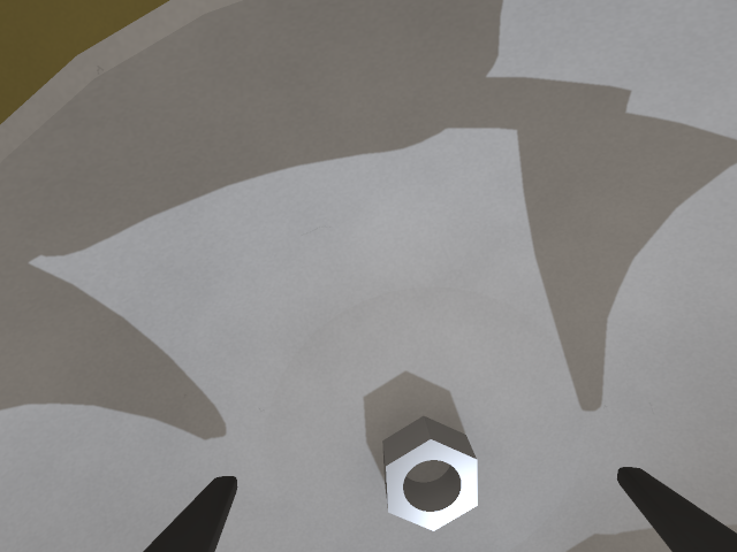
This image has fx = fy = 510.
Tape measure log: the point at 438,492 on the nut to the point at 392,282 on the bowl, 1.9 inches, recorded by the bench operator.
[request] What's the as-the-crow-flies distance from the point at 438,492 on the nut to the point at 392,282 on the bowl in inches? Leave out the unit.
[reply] 1.9
